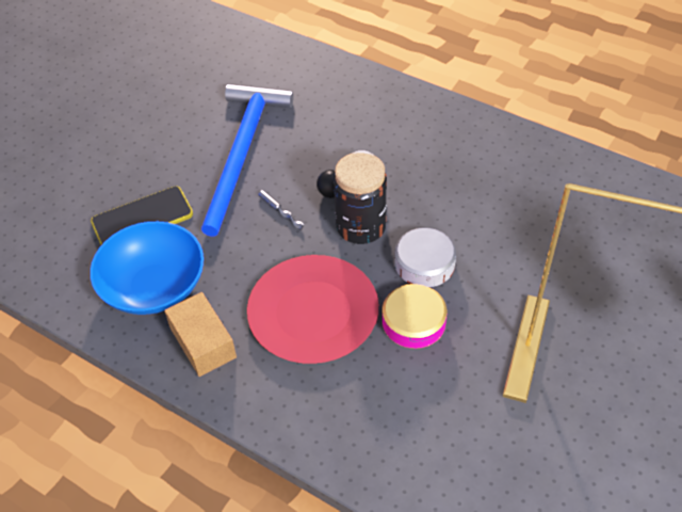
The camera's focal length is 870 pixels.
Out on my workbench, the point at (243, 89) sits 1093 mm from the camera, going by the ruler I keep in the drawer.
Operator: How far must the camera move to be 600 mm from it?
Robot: 493 mm.
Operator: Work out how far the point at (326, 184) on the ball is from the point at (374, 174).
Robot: About 97 mm.
